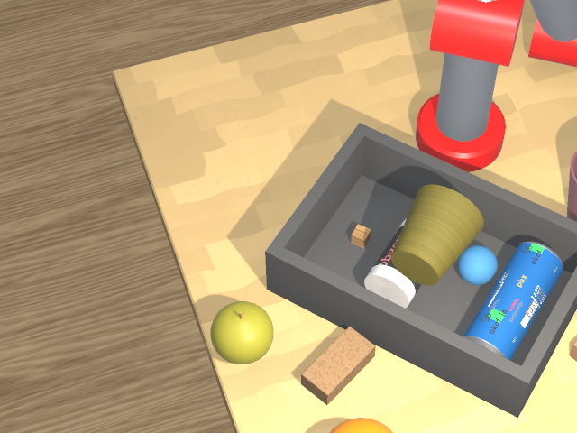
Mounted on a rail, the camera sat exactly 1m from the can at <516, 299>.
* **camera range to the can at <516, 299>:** 1m
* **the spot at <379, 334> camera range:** 1.02m
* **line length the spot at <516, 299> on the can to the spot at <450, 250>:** 0.07m
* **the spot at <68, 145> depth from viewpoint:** 2.05m
